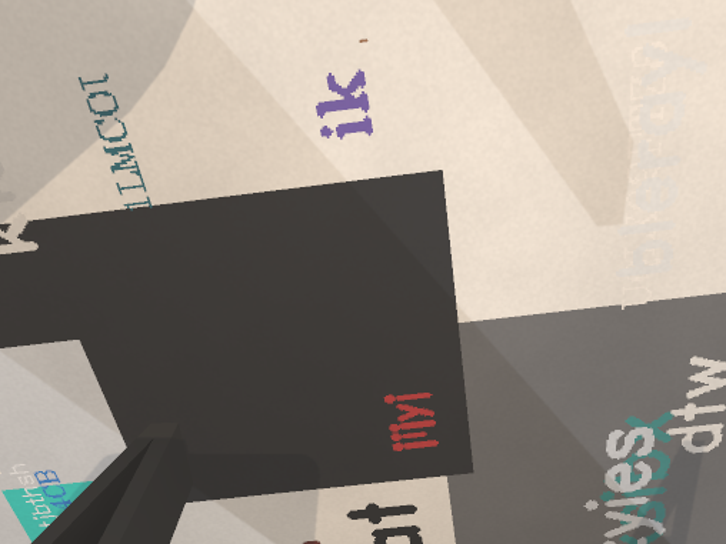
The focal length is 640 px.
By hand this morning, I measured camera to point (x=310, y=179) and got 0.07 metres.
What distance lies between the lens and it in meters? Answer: 0.07 metres
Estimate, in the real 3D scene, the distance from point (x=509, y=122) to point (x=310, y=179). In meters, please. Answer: 0.02 metres
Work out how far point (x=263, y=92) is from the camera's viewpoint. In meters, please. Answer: 0.07 metres
